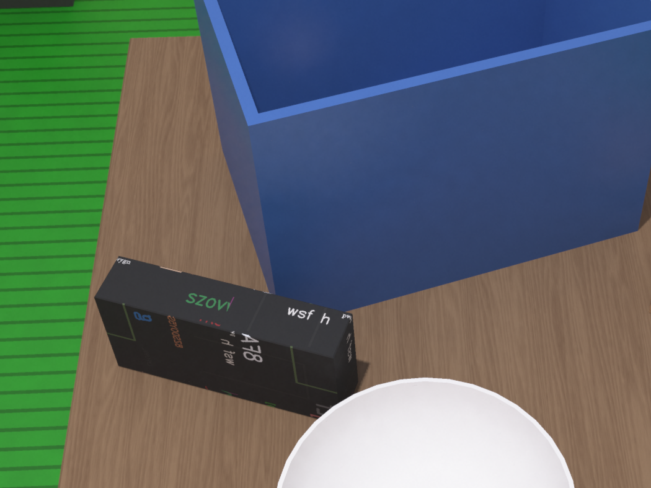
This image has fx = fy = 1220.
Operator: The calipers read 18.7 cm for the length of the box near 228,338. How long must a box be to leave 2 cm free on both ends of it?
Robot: It works out to 22.7 cm.
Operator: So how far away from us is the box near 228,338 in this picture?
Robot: It's 83.5 cm away.
